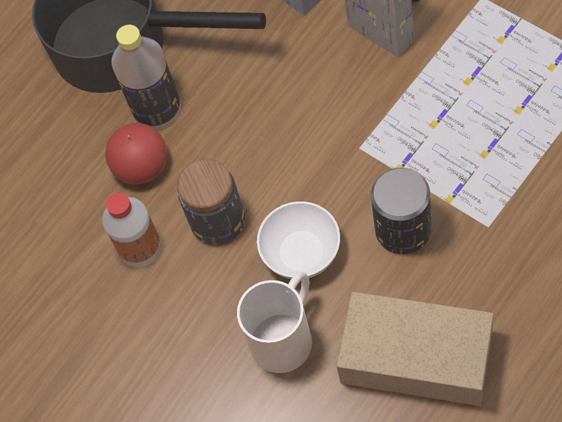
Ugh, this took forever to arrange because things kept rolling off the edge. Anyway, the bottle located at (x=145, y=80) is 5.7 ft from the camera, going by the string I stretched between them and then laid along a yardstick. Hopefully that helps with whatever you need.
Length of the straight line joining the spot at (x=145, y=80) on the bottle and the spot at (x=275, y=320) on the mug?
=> 1.2 ft.
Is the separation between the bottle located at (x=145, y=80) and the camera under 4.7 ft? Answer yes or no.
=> No.
